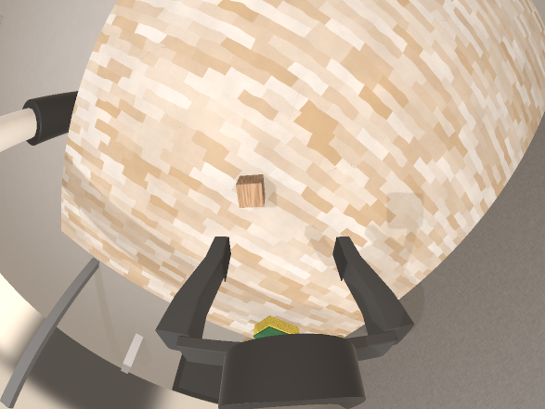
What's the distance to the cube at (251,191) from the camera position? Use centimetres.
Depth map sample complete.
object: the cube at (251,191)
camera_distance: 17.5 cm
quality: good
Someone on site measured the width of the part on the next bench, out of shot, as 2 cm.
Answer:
17.5 cm
